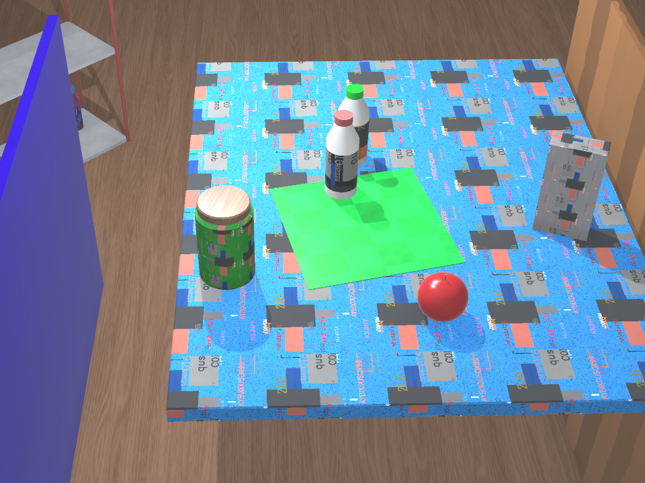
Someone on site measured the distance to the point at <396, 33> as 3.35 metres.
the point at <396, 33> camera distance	3.35 metres
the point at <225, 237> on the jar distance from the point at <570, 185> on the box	0.54 metres
